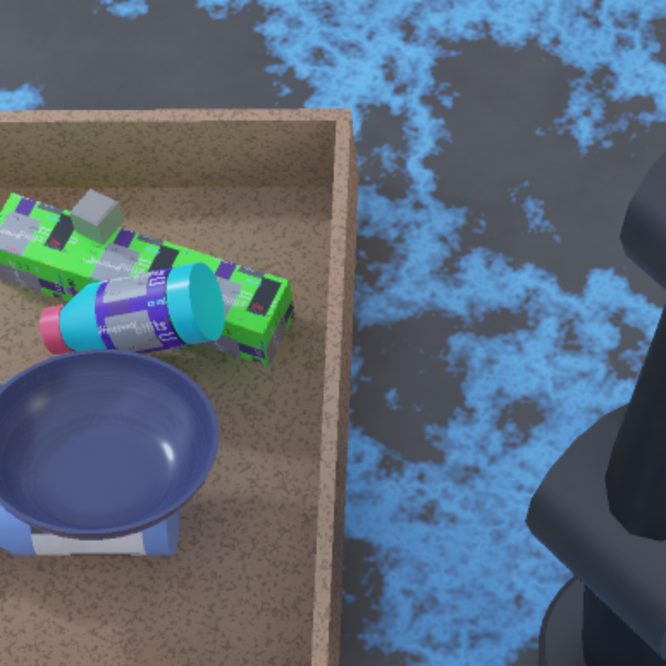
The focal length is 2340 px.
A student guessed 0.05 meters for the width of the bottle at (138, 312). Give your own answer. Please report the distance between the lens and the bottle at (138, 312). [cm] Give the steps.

Real size ≈ 4.6 cm
Opposite edges: (124, 278), (138, 352)
Size in the image = √((138 − 124)² + (352 − 278)²) = 75 px
Distance = focal length × real size ÷ size in the image = 2340 × 4.6 ÷ 75 = 143.5 cm
